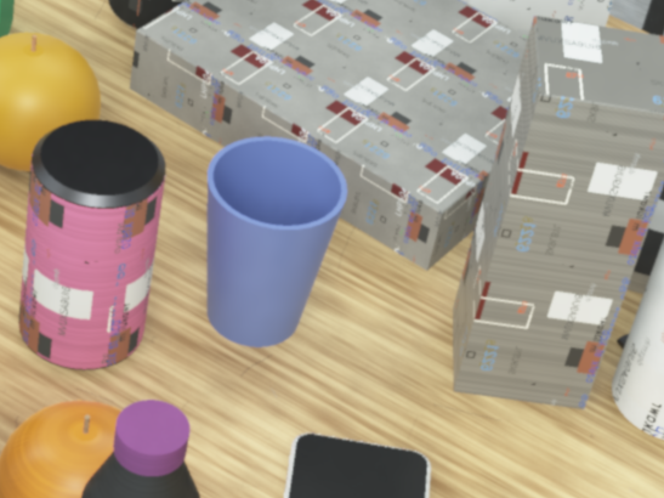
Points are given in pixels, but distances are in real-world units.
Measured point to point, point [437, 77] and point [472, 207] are 9.9 cm apart.
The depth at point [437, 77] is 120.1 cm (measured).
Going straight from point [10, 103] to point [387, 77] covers 23.4 cm.
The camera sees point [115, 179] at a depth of 96.9 cm.
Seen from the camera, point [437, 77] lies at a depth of 120.1 cm.
